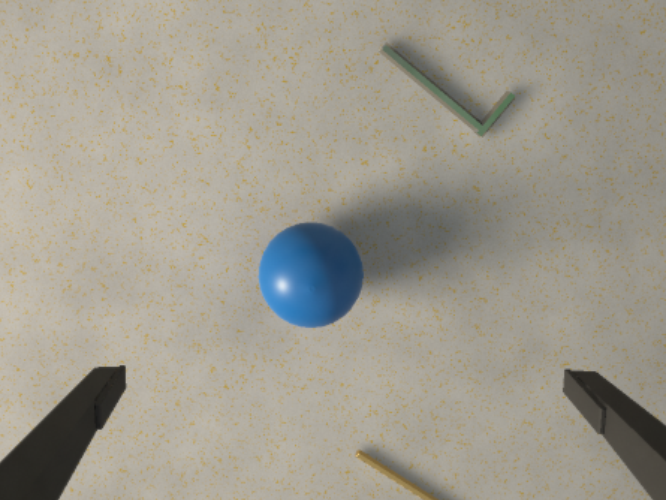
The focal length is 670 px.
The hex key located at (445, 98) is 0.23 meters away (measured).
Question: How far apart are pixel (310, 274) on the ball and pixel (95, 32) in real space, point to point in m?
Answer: 0.112 meters

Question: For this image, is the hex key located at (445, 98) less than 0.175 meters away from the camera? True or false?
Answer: false

